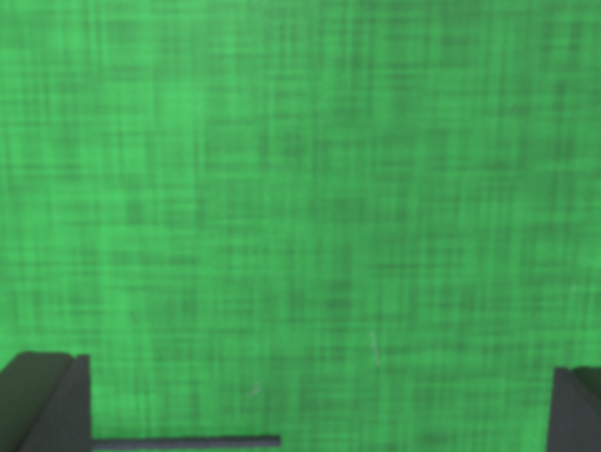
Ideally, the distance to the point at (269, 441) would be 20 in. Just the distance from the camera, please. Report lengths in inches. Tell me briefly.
Approximately 9.1 in.

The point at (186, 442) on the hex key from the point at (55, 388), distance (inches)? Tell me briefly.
Approximately 5.8 in.

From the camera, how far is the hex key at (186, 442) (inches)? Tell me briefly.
9.1 in.

